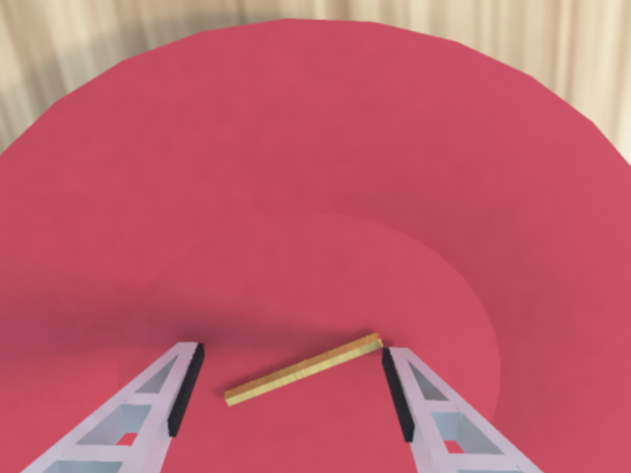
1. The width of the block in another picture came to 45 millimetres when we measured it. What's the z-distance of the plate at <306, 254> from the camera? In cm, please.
10.4 centimeters
